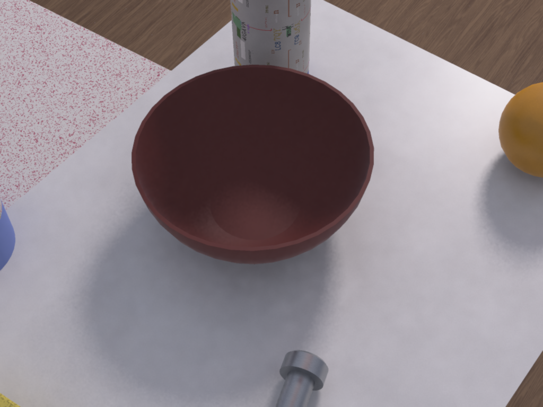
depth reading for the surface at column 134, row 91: 0.768 m
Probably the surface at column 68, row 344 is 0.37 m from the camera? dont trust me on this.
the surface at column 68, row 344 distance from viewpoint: 0.619 m
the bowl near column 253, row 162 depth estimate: 0.71 m
